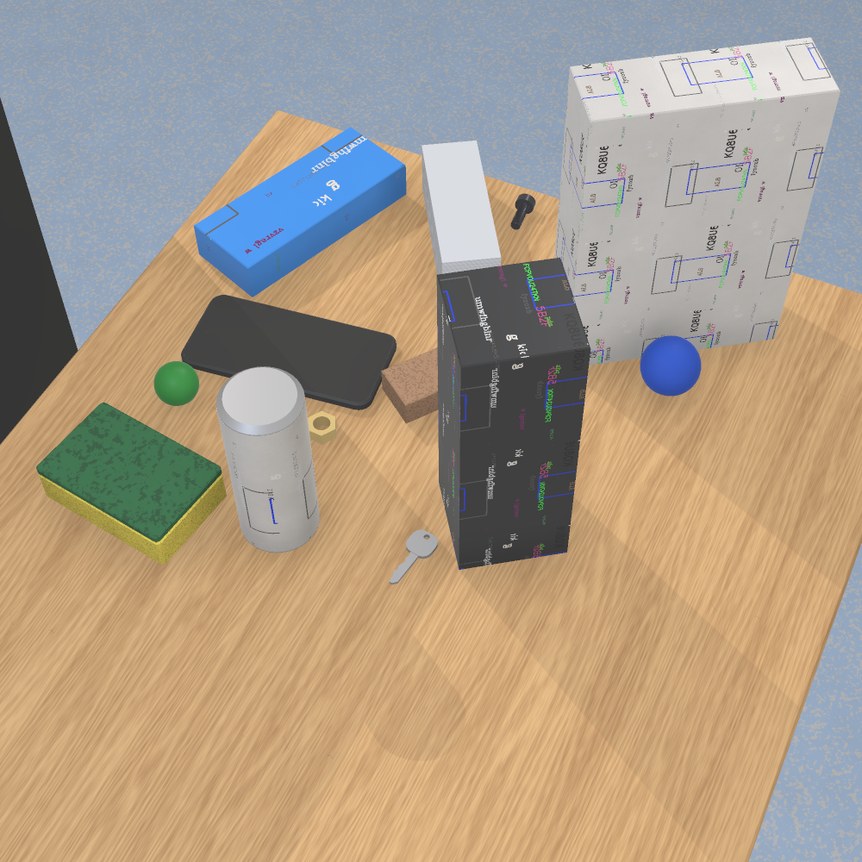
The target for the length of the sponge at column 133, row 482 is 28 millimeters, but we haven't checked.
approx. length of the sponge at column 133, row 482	110 millimeters.
